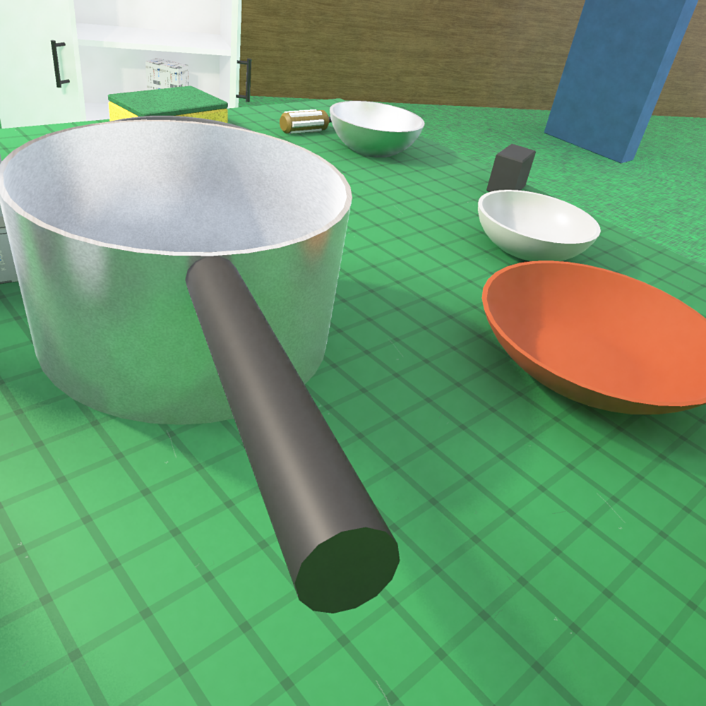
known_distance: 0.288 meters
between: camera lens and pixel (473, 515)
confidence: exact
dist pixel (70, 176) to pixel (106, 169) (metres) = 0.024
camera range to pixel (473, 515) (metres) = 0.288
